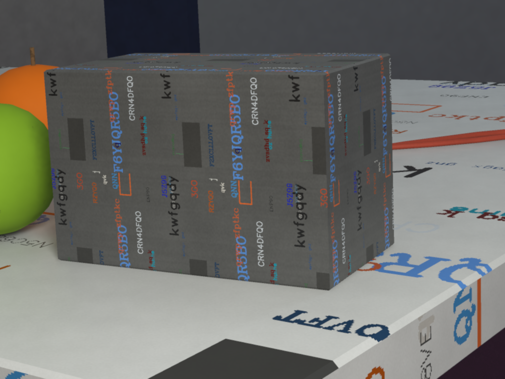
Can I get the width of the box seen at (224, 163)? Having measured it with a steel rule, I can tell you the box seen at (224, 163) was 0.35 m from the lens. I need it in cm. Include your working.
Distance: about 35.0 cm, as given
Opposite edges: (51, 171), (392, 171)
Size in pixels = 392 - 51 = 341 px
Focal length: about 1120 px
True size = distance * size in pixels / focal length = 35.0 * 341 / 1120 = 10.7 cm
